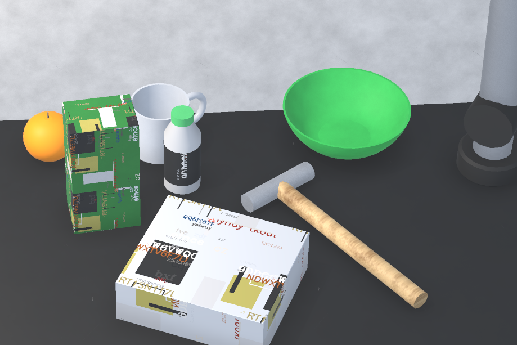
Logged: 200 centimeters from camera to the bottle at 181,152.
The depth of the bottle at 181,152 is 200 centimeters.
